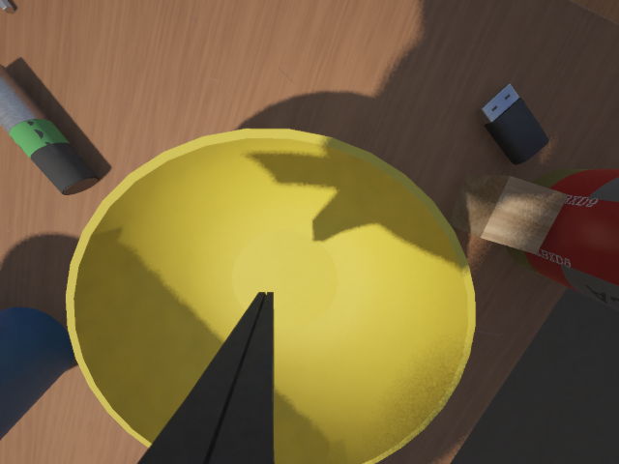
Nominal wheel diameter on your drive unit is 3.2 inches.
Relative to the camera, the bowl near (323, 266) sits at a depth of 6.3 inches.
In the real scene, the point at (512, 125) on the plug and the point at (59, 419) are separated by 14 inches, point to point.
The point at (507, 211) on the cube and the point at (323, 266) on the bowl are 3.9 inches apart.
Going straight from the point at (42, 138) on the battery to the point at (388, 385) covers 8.6 inches.
